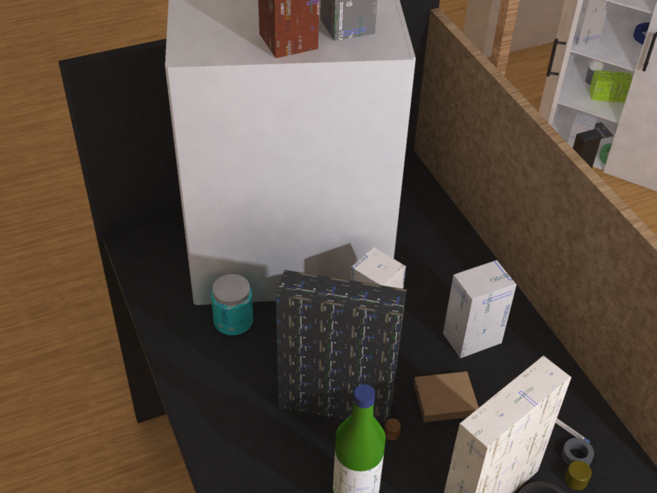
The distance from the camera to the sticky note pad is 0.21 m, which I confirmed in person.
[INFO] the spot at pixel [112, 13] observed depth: 3.89 m.
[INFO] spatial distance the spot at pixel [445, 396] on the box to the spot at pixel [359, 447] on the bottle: 0.34 m.
